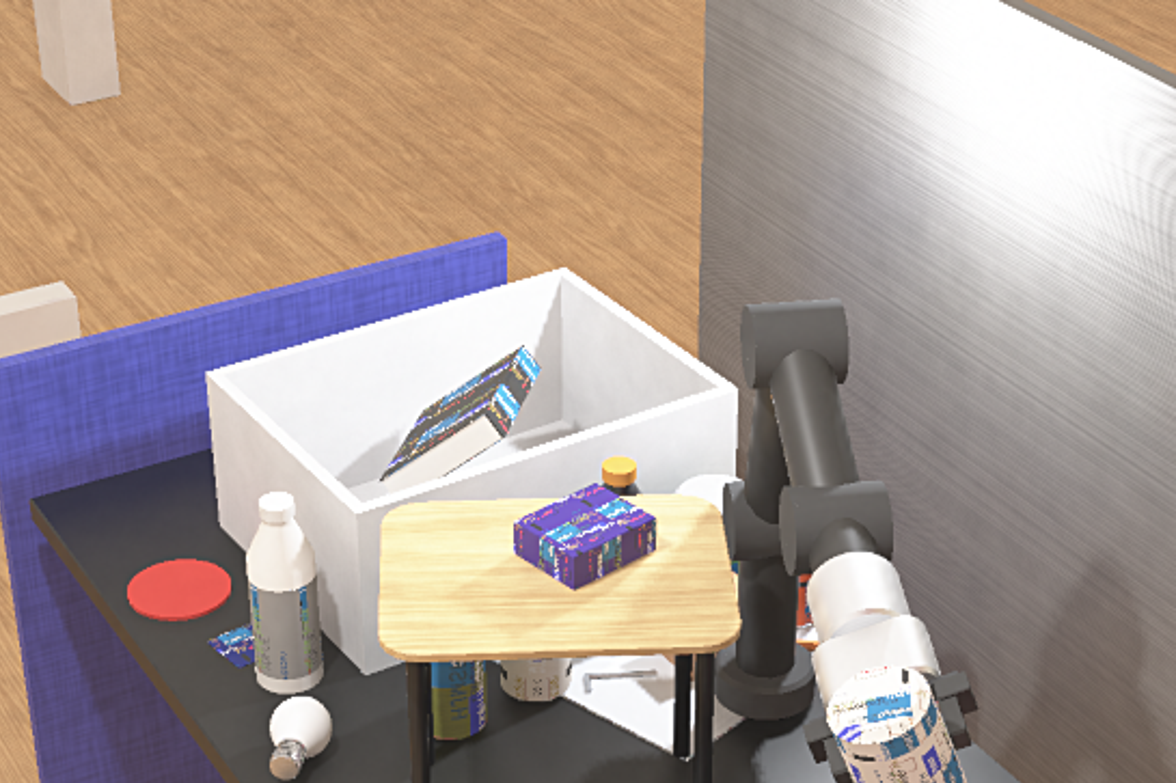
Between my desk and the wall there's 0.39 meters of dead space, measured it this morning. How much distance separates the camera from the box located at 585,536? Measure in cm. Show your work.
Actual size ≈ 9.8 cm
Endpoints: (528, 562), (641, 509)
Apparent size = √((641 − 528)² + (562 − 509)²) = 125 px
Focal length ≈ 2580 px
Distance = focal length × actual size ÷ apparent size = 2580 × 9.8 ÷ 125 = 202.3 cm
